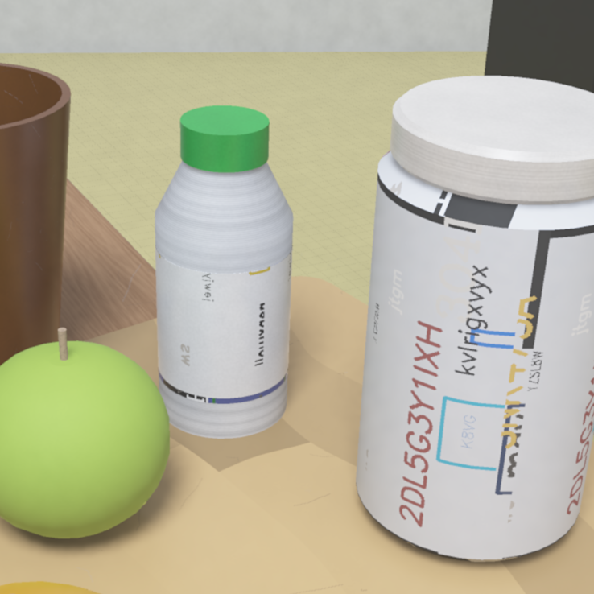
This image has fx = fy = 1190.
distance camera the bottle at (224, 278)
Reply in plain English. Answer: Looks like 40.2 centimeters.
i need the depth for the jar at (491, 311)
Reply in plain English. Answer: Roughly 32.8 centimeters.
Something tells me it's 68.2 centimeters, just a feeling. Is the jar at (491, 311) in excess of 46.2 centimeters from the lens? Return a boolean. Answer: false
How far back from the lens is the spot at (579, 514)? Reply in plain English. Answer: It's about 40 centimeters away.
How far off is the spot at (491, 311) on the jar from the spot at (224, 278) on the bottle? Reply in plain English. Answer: About 10.8 centimeters, straight-line.
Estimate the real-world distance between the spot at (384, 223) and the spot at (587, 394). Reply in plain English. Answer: I'd say 8 centimeters.
